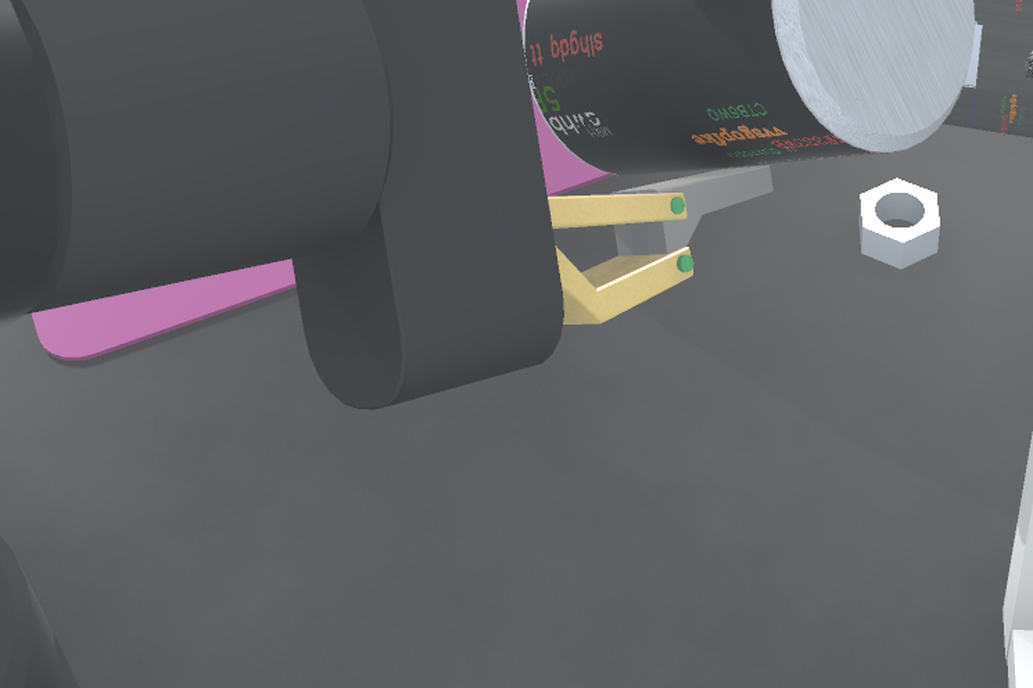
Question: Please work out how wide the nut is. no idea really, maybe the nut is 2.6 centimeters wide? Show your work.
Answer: Distance: about 64.0 cm
Endpoints: (860, 224), (939, 224)
Apparent size = 939 - 860 = 79 px
Focal length: about 1920 px
Actual size = distance * apparent size / focal length = 64.0 * 79 / 1920 = 2.6 cm
